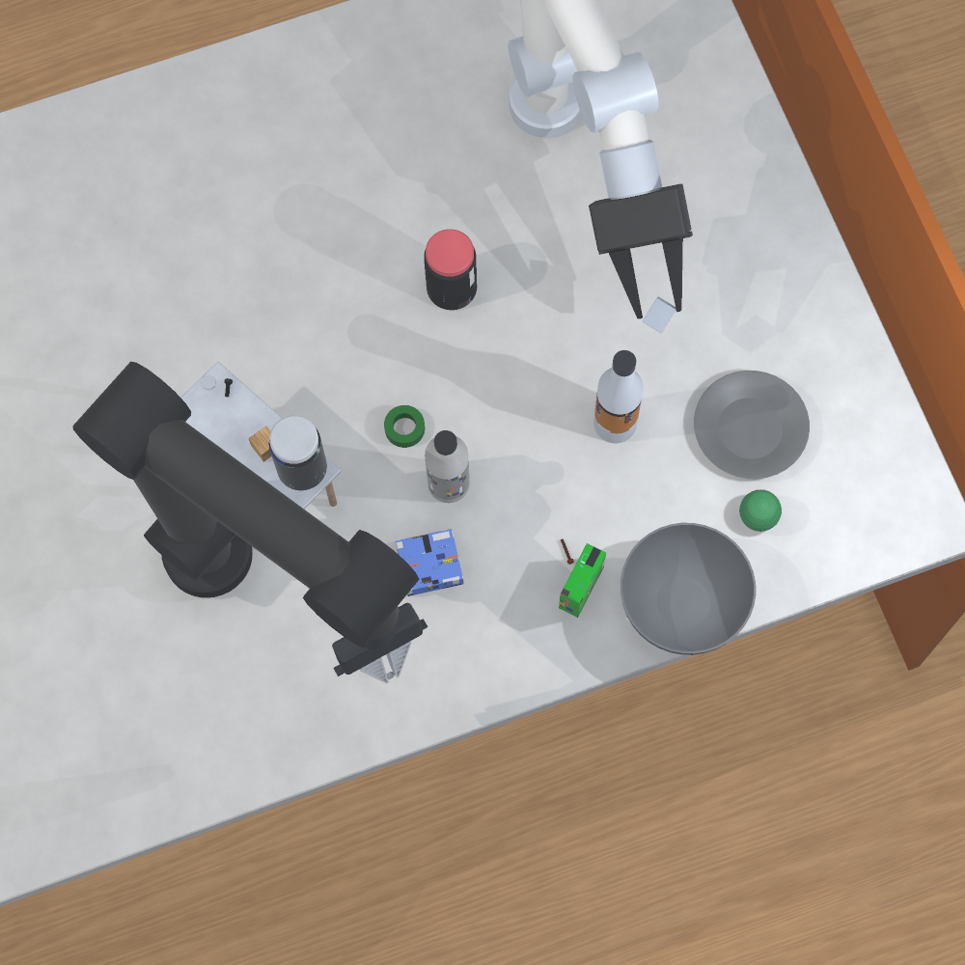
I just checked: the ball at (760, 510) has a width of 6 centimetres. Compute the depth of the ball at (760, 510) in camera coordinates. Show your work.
Physical span ≈ 6.0 cm (your figure)
Opposite edges: (745, 496), (775, 525)
Span in pixels = √((775 − 745)² + (525 − 496)²) = 42 px
Focal length ≈ 2040 px
Distance from the camera = focal length × physical span / span in pixels = 2040 × 6.0 / 42 = 291.4 cm
